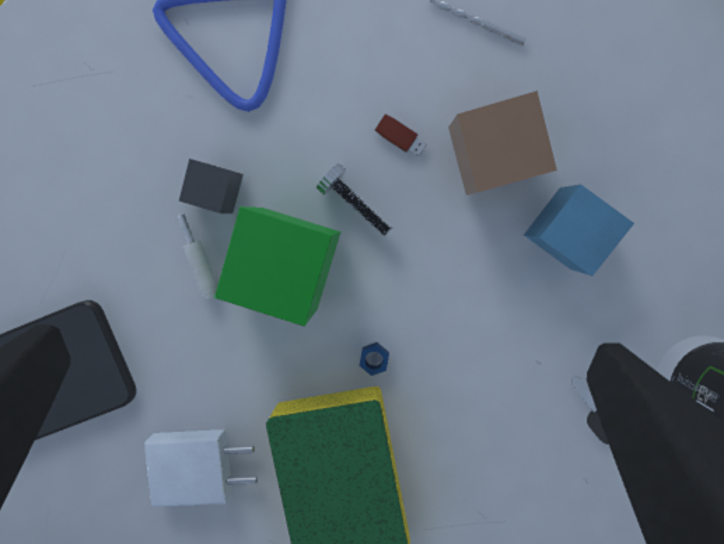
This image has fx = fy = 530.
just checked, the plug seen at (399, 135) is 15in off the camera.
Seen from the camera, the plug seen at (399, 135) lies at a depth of 15in.
